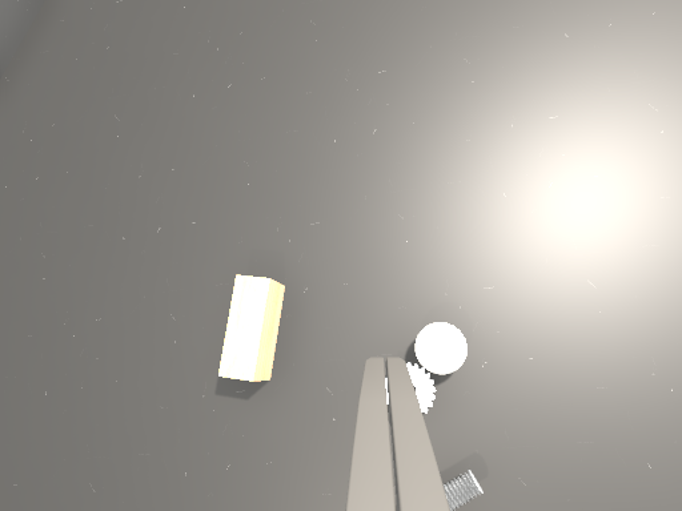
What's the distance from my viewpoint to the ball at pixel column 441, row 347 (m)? The camera is 0.375 m from the ball at pixel column 441, row 347.
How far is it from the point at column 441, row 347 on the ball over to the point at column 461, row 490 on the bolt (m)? Somewhere around 0.109 m.
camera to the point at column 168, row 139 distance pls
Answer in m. The depth is 0.52 m.
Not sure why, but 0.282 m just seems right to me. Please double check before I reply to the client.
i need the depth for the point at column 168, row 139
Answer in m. I'd estimate 0.52 m.
